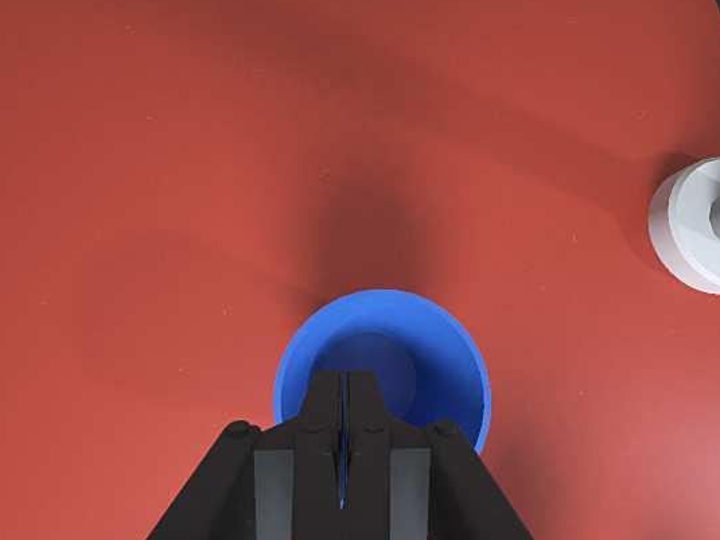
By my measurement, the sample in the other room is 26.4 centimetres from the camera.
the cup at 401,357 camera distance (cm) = 24.9
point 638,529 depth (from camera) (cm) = 24.4
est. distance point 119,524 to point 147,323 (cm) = 11
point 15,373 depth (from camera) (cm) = 23.7
